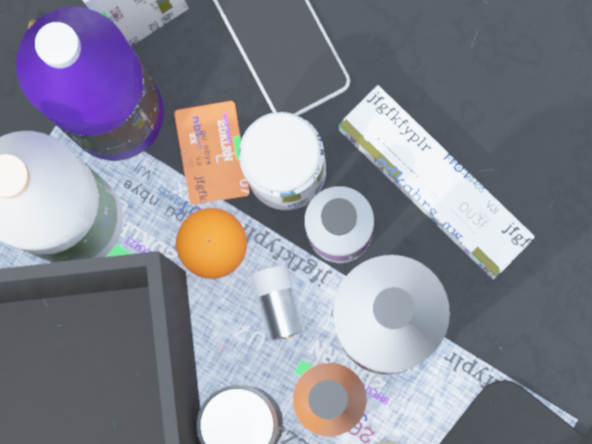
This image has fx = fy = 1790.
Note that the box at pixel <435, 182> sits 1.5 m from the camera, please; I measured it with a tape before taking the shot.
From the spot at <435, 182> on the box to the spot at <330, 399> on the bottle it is 0.28 m.
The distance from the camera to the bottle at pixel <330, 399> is 1.3 m.
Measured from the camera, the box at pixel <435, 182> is 1.5 m away.
